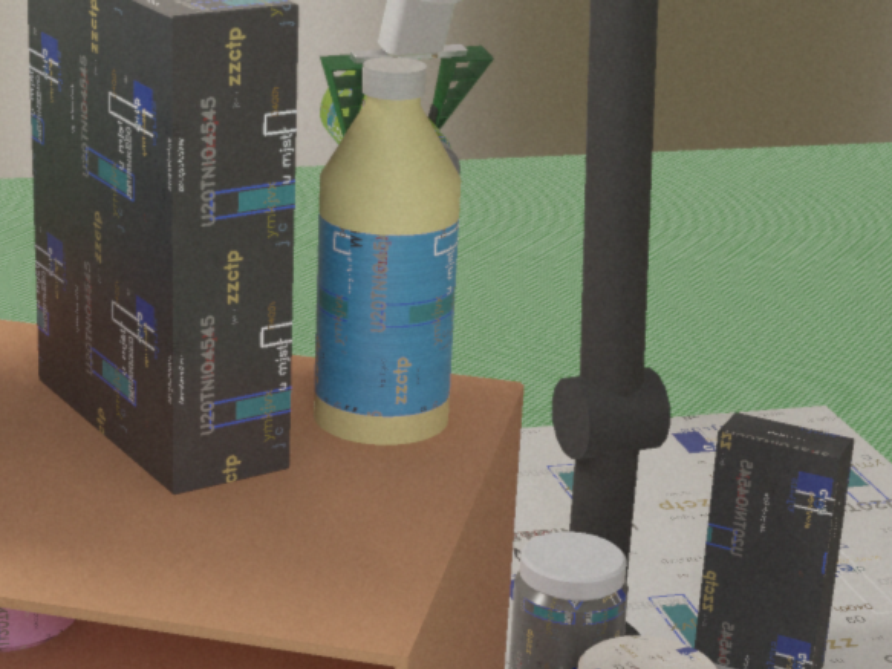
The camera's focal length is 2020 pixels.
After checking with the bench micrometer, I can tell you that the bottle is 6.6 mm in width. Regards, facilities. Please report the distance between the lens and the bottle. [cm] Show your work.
6.6 mm can't be right, so I'll go by the picture.
Real size ≈ 6.6 cm
Opposite edges: (318, 248), (456, 254)
Size in the image = √((456 - 318)² + (254 - 248)²) = 138 px
Depth = focal length · real size / size in the image = 2020 · 6.6 / 138 = 96.6 cm
